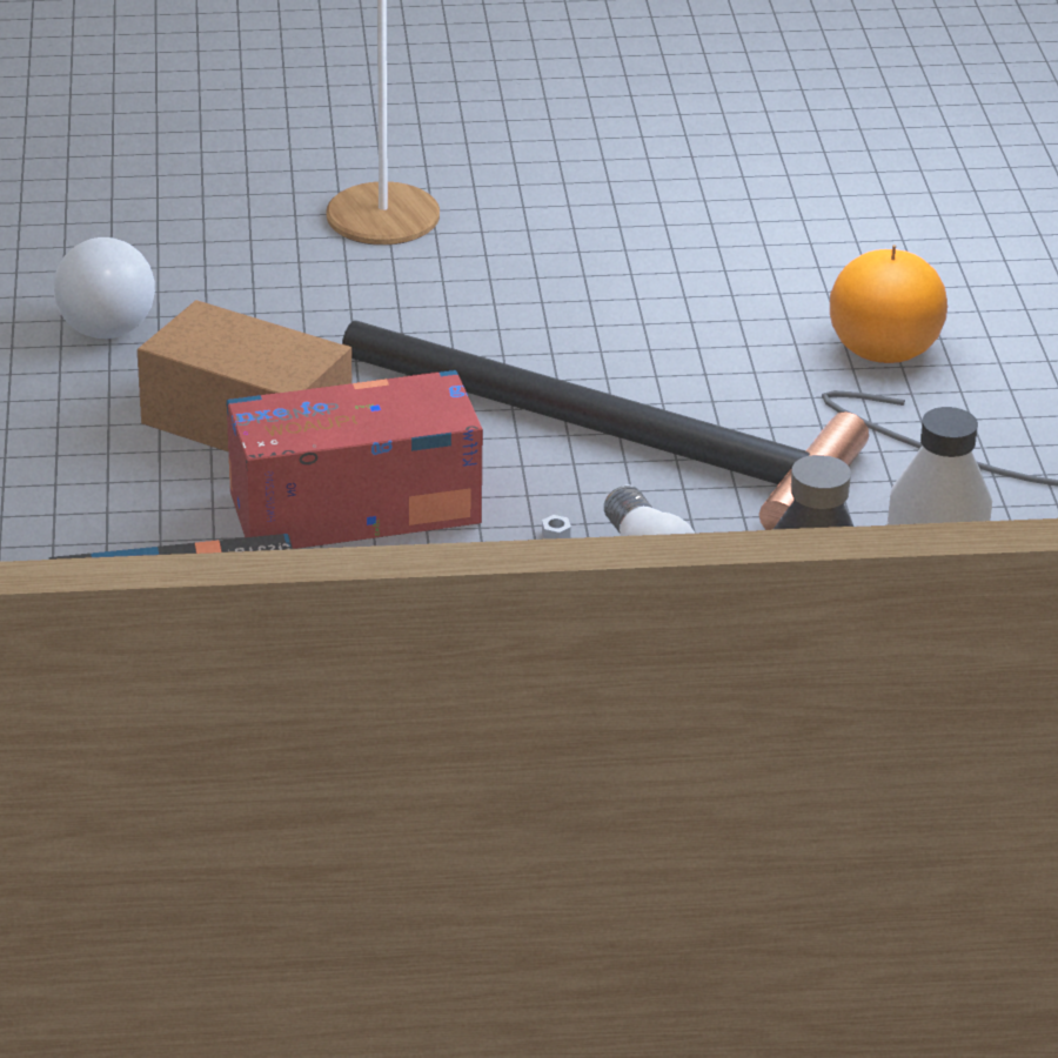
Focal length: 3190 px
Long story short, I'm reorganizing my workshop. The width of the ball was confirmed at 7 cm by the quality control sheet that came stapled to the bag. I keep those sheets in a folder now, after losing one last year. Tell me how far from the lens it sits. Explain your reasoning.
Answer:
True size = 7.0 cm, as given
Opposite edges: (59, 310), (148, 266)
Size in the image = √((148 - 59)² + (310 - 266)²) = 99 px
Distance from the camera = focal length · true size / size in the image = 3190 · 7.0 / 99 = 225.6 cm
